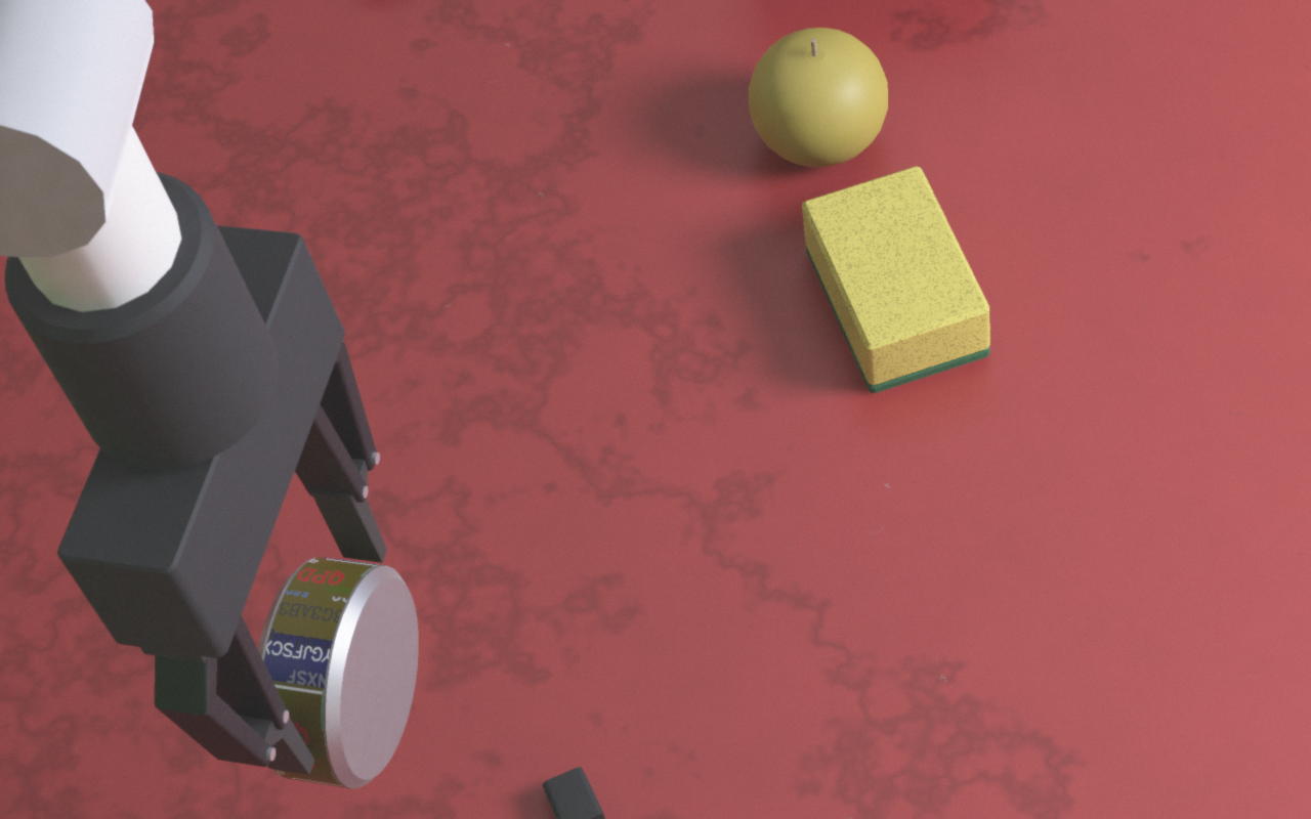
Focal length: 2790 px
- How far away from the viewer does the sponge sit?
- about 126.9 cm
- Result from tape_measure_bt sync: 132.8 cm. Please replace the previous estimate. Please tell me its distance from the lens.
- 132.8 cm
